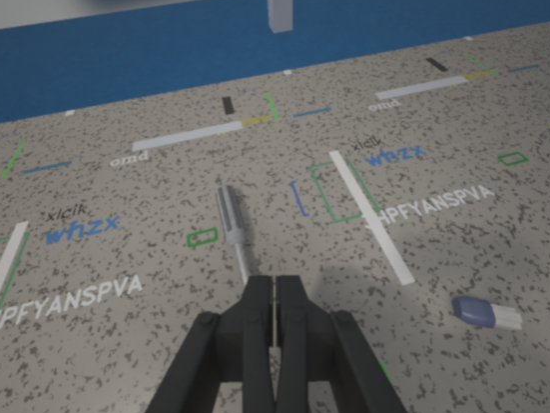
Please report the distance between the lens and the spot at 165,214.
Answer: about 0.207m
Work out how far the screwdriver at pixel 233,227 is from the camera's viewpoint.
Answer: about 0.178m
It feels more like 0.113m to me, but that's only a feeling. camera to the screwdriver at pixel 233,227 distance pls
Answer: about 0.178m
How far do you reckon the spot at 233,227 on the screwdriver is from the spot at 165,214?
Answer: about 0.074m
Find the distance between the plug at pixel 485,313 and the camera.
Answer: about 0.144m
